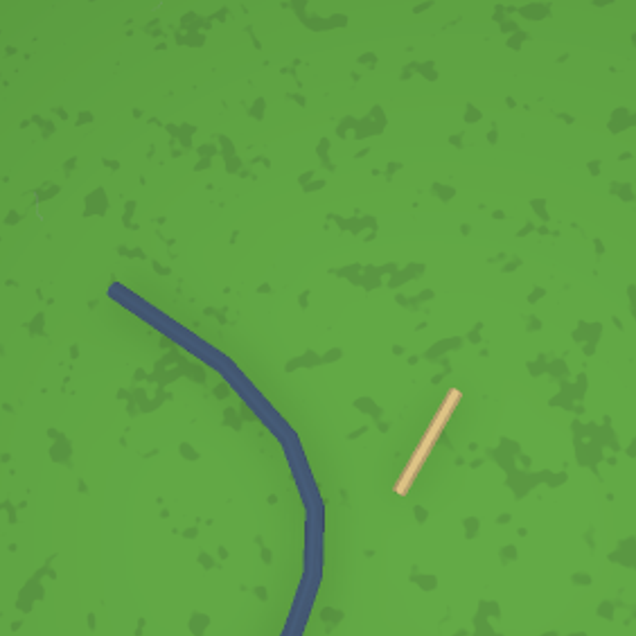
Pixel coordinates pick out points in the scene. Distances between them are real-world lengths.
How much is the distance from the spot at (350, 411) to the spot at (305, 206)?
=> The 3D distance between the spot at (350, 411) and the spot at (305, 206) comes to 2.6 inches.
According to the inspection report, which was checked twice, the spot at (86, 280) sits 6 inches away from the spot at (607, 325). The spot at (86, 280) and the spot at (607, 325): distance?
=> In the real scene, the spot at (86, 280) and the spot at (607, 325) are separated by 6 inches, point to point.
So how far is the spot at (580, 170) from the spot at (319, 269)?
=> The direct distance between the spot at (580, 170) and the spot at (319, 269) works out to 3.1 inches.
